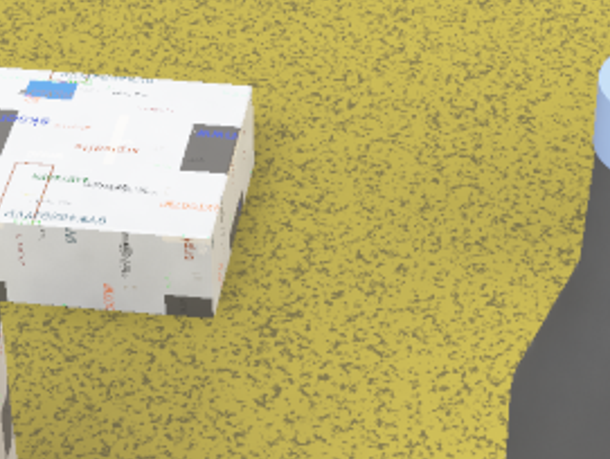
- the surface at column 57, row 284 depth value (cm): 78.7
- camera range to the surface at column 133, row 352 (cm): 77.6
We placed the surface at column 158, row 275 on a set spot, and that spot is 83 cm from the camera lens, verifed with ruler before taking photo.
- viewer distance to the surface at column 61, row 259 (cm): 83.2
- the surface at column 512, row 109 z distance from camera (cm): 94.2
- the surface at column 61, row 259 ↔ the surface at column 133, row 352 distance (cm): 4.2
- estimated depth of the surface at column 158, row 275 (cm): 83
